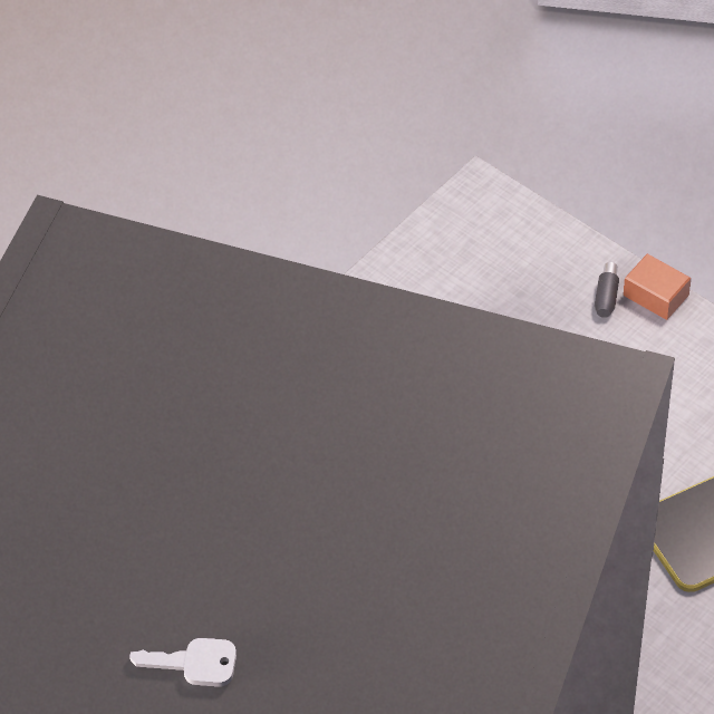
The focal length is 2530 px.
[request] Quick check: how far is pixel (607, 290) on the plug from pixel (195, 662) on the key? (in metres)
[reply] 0.945 meters
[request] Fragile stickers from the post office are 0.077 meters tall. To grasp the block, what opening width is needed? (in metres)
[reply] 0.047 meters
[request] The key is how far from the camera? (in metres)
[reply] 1.065 meters
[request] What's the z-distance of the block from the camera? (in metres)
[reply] 1.953 meters
